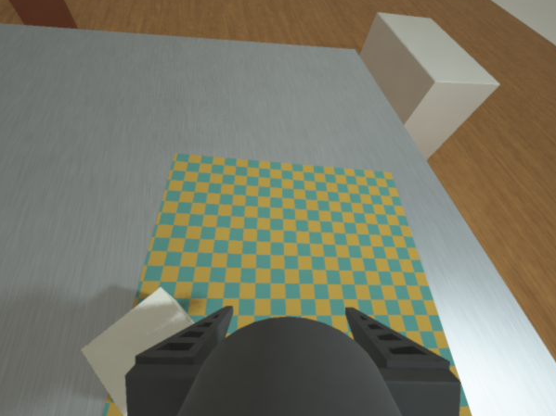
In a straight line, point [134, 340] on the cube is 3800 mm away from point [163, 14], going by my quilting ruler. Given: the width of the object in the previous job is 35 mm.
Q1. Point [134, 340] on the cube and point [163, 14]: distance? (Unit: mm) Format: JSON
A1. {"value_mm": 3800}

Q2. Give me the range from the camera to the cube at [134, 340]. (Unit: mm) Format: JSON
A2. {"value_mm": 201}

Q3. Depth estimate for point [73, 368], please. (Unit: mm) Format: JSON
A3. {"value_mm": 240}

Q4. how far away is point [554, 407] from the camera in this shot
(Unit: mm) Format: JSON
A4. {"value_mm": 282}

